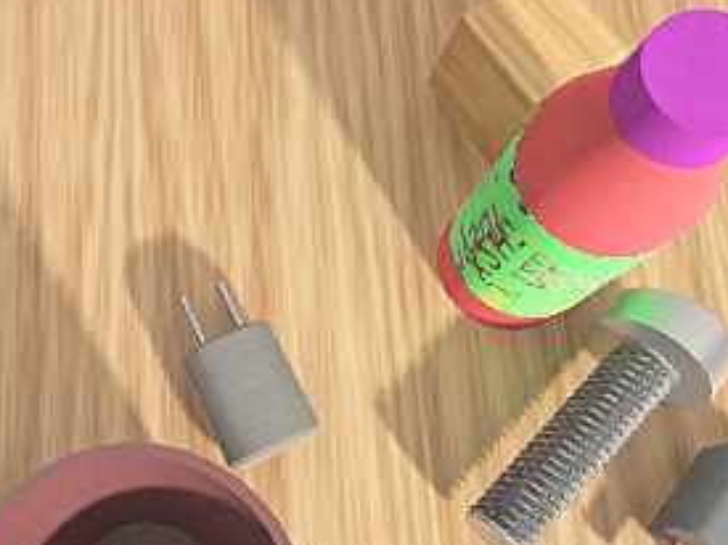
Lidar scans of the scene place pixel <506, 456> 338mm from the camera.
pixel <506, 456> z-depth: 338mm
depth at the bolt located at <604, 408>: 315mm
